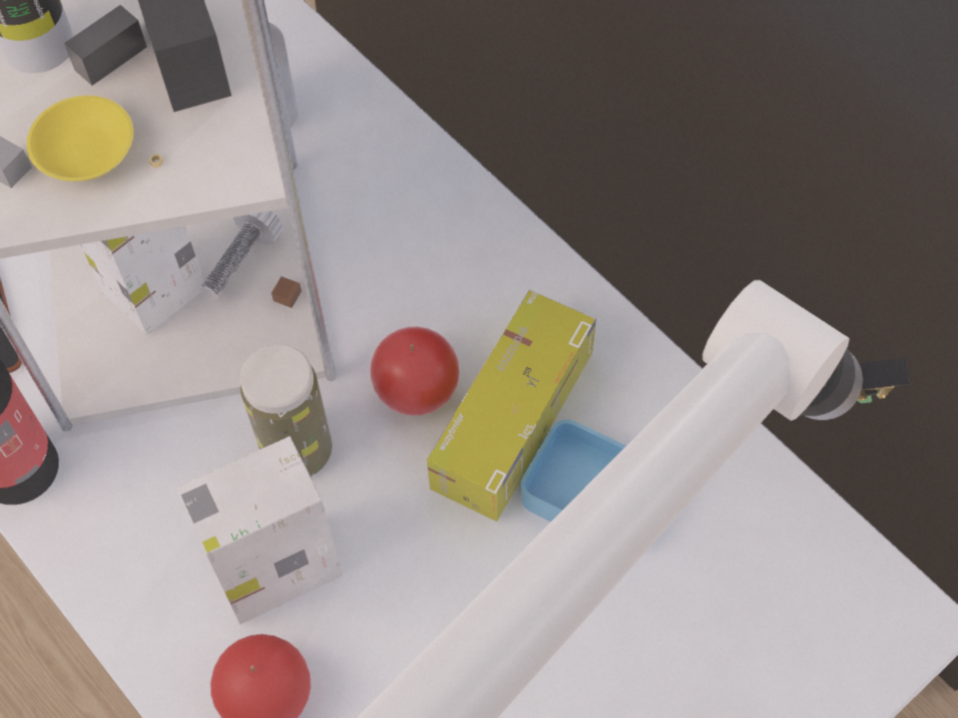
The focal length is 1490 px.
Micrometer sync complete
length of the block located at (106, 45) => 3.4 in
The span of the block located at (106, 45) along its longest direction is 3.4 in.
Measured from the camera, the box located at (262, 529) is 62.3 in away.
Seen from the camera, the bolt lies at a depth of 76.9 in.
